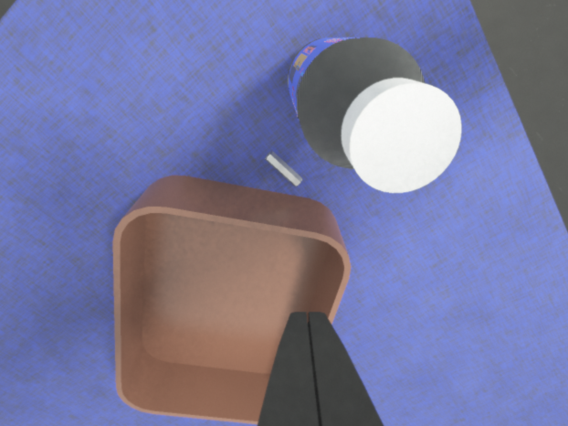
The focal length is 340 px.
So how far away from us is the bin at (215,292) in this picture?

Its depth is about 315 mm.

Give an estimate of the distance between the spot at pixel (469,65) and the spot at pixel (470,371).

Looks like 328 mm.

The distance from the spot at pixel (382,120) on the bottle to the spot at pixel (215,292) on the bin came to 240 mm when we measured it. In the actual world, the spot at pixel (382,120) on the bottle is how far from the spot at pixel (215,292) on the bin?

It comes to 240 mm.

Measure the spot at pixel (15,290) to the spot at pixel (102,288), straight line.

73 mm

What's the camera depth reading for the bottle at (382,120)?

That's 81 mm.

